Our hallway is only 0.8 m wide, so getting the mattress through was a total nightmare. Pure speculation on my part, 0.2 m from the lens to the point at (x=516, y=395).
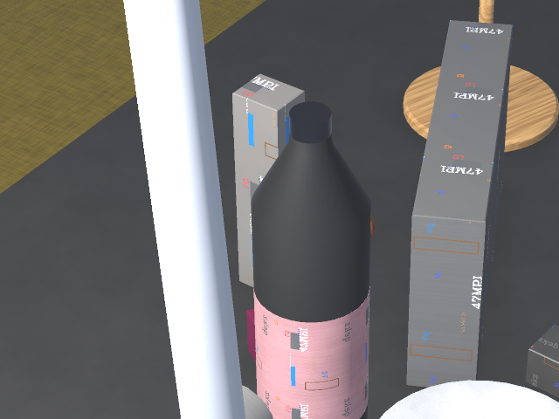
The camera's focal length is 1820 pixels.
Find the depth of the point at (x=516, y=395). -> roughly 1.5 m
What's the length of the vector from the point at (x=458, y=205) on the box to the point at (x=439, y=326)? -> roughly 0.1 m
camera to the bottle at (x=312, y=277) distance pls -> roughly 1.3 m
